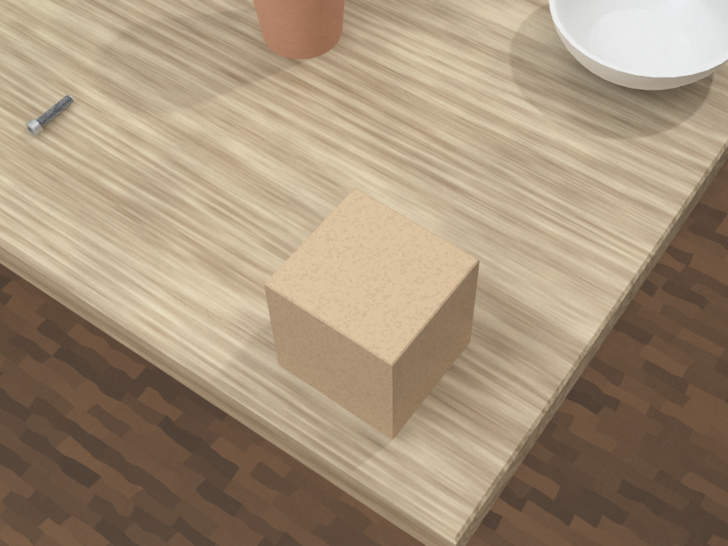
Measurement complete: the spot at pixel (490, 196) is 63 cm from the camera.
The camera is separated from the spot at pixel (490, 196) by 63 cm.
